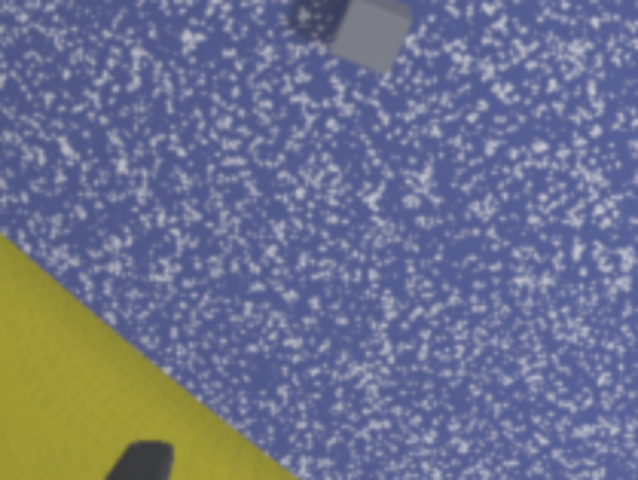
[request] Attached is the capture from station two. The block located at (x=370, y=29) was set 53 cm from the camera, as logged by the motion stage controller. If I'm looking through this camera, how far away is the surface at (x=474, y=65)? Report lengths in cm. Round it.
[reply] 58 cm.
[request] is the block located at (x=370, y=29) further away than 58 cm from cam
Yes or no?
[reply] no
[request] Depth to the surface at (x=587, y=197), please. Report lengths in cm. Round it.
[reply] The depth is 61 cm.
